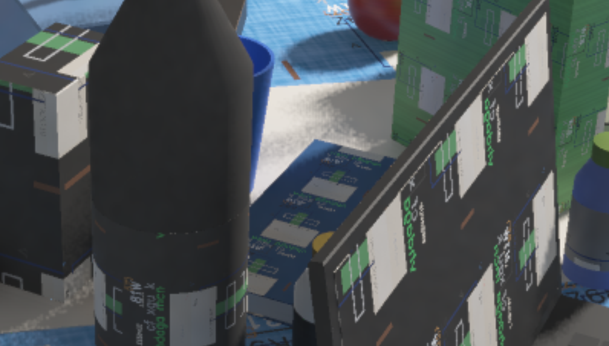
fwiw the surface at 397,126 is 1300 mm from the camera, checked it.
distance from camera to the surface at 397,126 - 1300 mm
